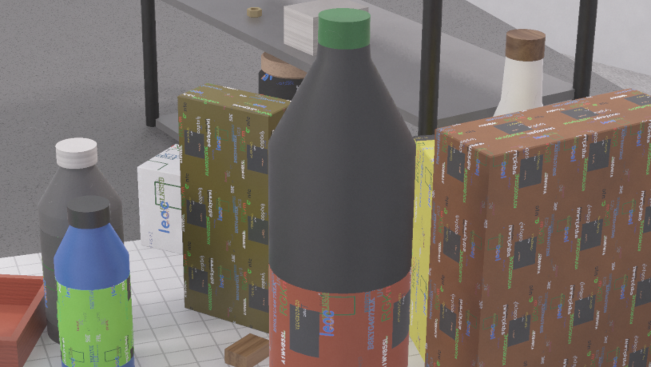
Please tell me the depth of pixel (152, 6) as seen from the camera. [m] 1.477
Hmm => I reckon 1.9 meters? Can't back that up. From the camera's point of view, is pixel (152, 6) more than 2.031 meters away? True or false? false
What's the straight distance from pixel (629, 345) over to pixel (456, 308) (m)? 0.153
